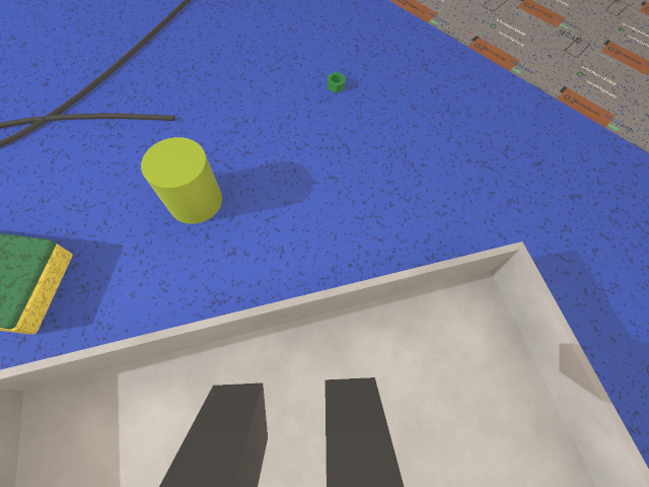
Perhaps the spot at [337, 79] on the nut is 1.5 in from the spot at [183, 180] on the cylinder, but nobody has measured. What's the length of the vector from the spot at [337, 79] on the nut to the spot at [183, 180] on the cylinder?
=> 7.4 in.
